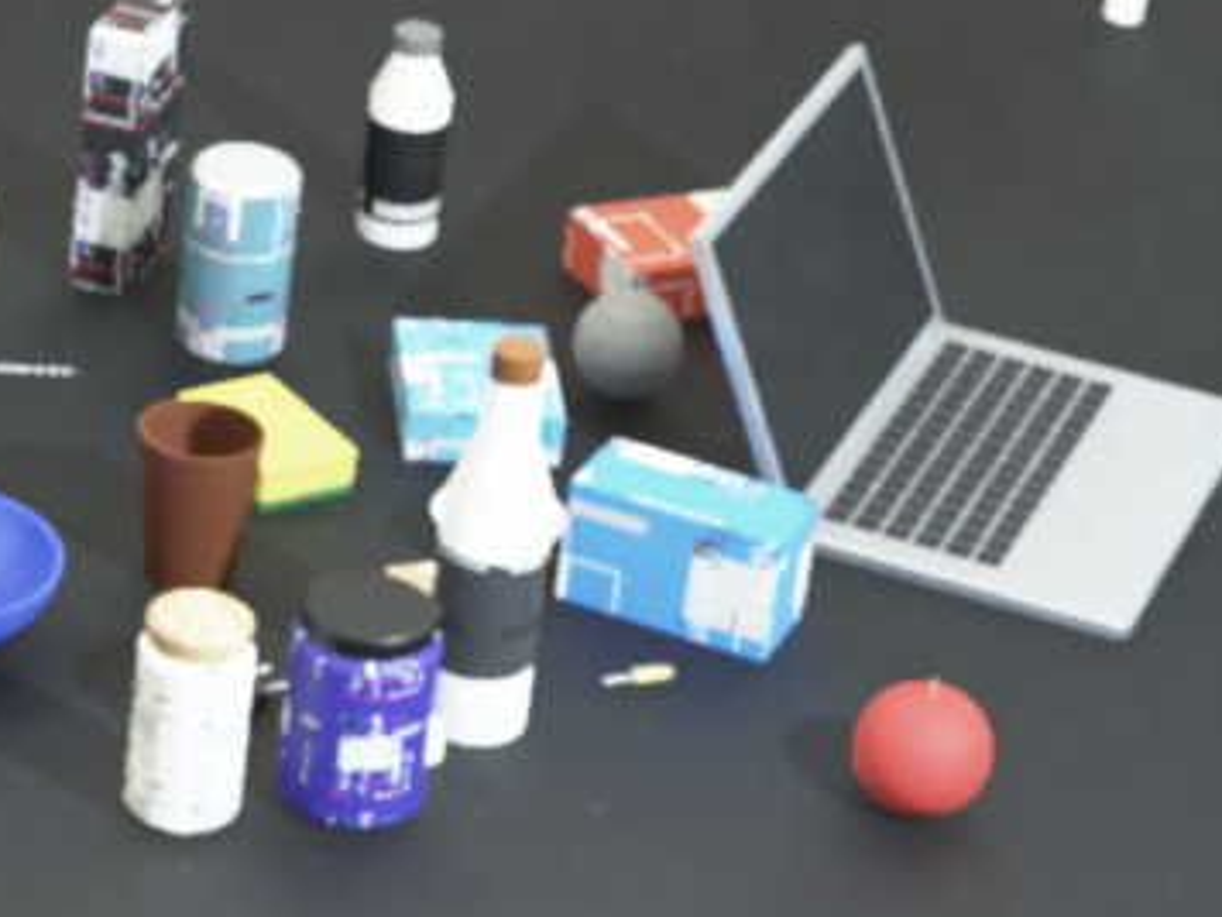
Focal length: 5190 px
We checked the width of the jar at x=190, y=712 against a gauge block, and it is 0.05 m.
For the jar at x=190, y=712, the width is 0.05 m.
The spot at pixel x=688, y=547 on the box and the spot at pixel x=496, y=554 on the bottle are 0.16 m apart.
